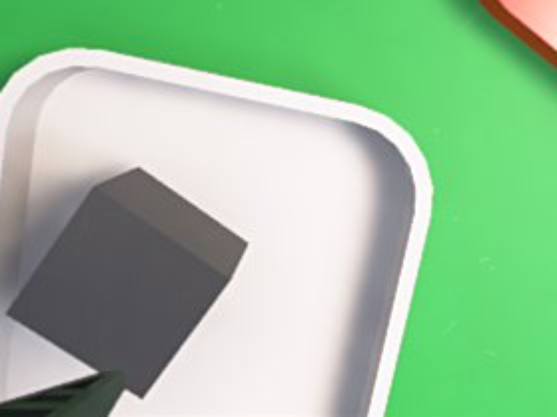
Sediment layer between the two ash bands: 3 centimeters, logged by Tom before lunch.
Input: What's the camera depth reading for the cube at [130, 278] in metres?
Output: 0.255 metres
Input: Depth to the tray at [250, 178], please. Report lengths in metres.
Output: 0.305 metres
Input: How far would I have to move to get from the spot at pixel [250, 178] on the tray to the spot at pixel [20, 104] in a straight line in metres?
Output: 0.096 metres
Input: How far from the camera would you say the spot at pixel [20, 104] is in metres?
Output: 0.283 metres
